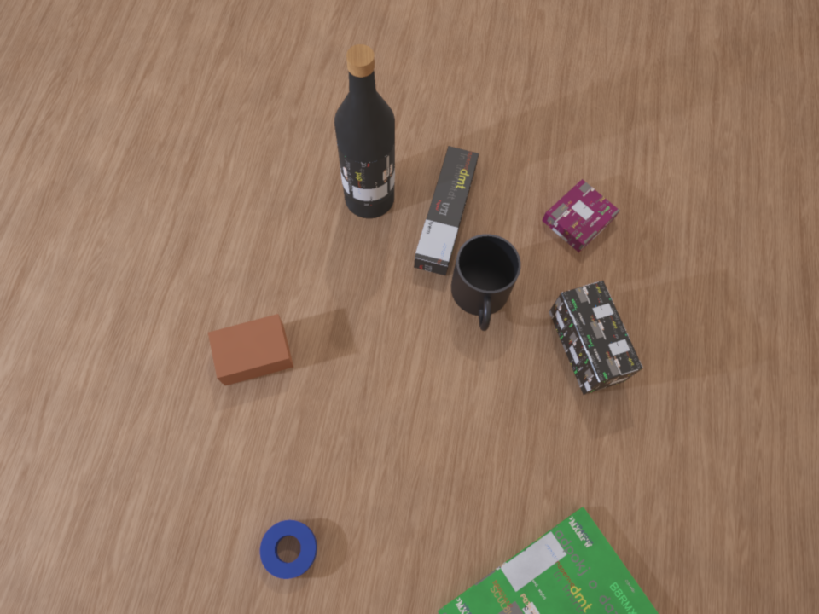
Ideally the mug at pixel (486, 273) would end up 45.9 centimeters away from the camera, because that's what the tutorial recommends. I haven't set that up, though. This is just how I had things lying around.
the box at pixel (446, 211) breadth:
4.8 centimeters
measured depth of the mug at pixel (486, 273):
94.4 centimeters
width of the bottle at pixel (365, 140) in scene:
7.2 centimeters
